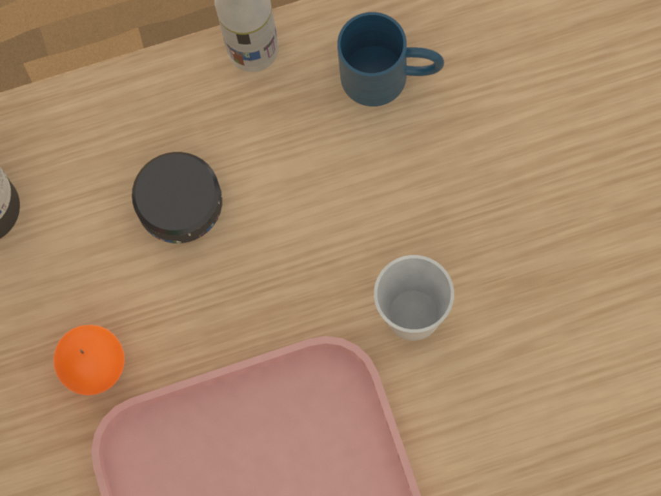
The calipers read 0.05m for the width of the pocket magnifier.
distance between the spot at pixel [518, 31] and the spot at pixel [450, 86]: 0.09m.
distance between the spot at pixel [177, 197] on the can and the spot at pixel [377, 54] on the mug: 0.25m.
